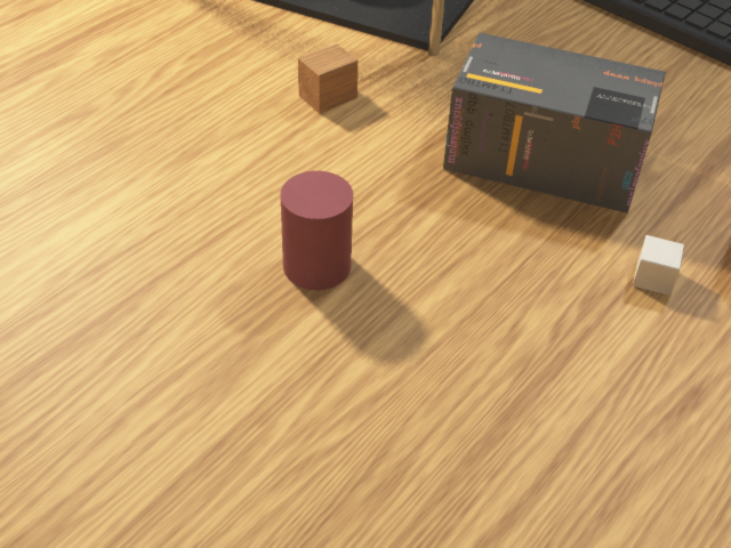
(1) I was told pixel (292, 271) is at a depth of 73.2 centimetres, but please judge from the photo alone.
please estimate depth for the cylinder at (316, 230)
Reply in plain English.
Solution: The camera is 57.6 centimetres from the cylinder at (316, 230).
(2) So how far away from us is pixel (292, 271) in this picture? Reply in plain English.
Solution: The camera is 60.8 centimetres from pixel (292, 271).
